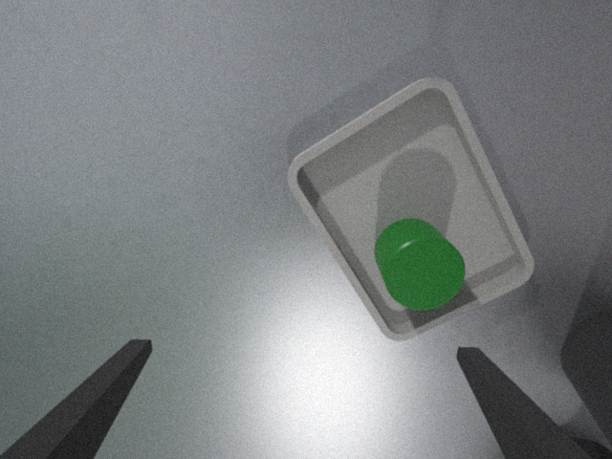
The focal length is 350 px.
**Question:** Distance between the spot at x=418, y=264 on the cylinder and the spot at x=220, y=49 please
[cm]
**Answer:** I'd say 14.2 cm.

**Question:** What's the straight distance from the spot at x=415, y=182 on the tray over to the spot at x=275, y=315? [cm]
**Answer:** approx 11.4 cm

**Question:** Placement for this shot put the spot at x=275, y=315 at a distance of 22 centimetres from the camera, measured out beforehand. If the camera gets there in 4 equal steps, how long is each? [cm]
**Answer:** That would be 5.5 cm.

